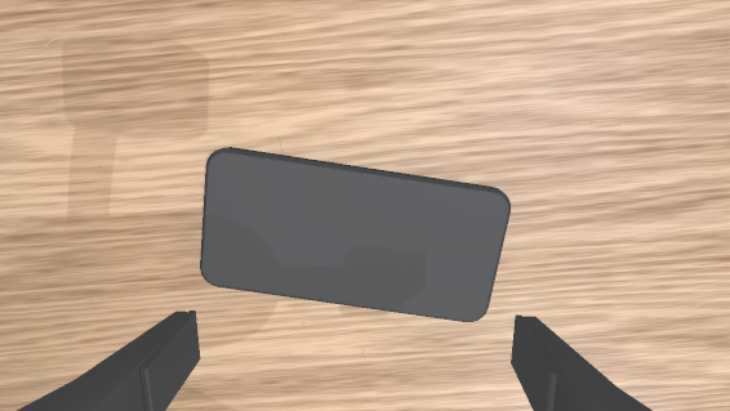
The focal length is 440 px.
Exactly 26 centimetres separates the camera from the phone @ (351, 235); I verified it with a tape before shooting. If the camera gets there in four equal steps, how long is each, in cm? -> 6.5 centimetres
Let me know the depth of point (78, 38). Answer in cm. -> about 24.9 centimetres
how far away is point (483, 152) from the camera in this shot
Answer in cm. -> about 25.5 centimetres
